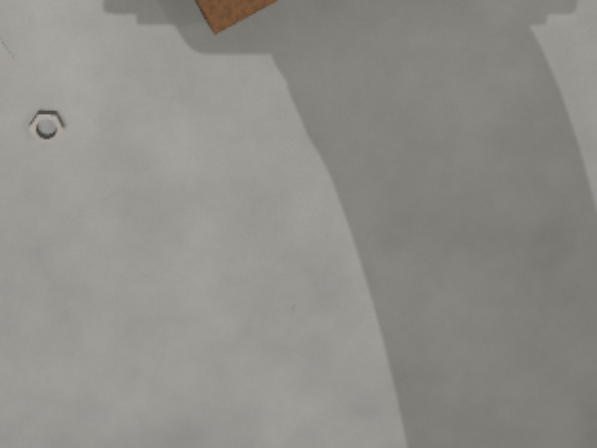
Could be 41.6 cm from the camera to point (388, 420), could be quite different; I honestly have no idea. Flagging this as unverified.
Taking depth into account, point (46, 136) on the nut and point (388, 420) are 22.2 cm apart.
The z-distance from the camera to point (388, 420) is 46.5 cm.
